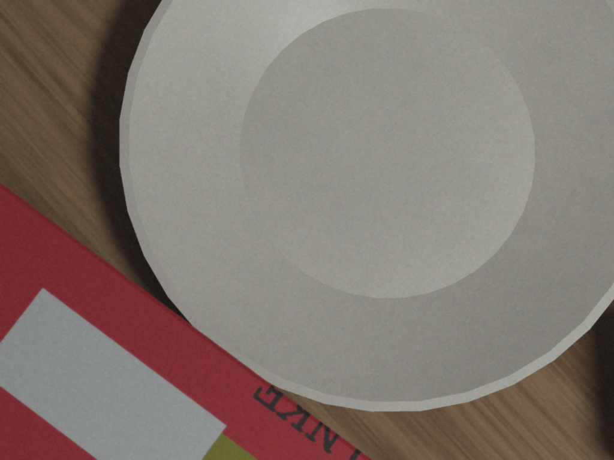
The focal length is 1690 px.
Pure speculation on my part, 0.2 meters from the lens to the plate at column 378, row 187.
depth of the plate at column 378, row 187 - 0.54 meters
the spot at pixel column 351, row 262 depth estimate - 0.536 meters
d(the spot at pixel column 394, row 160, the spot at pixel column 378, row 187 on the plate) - 0.01 meters
